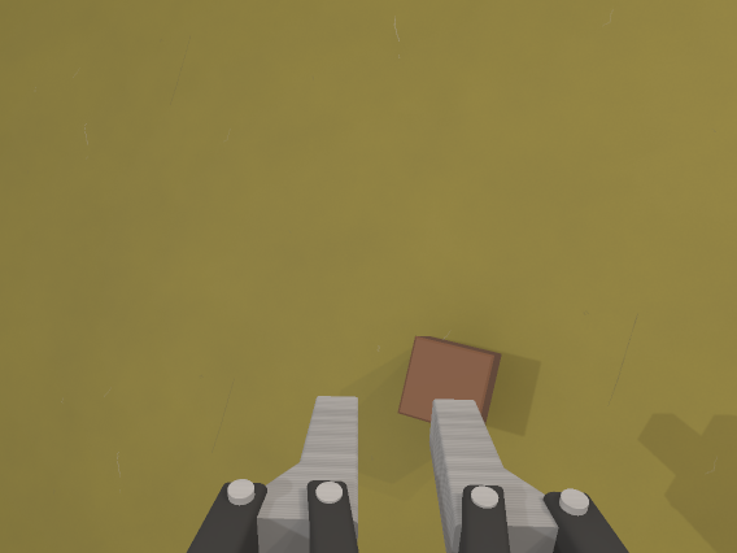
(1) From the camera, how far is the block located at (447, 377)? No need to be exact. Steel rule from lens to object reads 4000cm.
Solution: I think there's been a mix-up: it looks like 25cm, not 4000cm.
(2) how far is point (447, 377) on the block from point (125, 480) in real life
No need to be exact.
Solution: Approx. 19cm.
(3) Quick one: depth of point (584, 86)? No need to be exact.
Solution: Approx. 27cm.
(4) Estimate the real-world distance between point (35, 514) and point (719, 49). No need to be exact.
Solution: Approx. 41cm.
